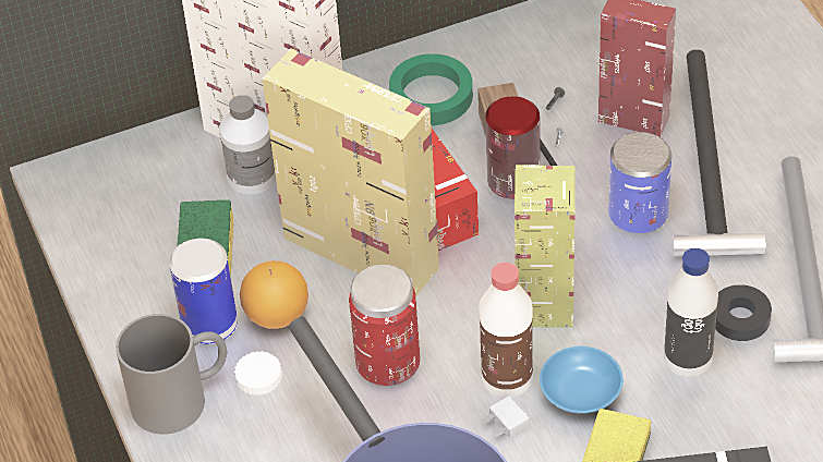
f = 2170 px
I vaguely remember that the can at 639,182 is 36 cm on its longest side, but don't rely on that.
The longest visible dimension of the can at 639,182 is 12 cm.
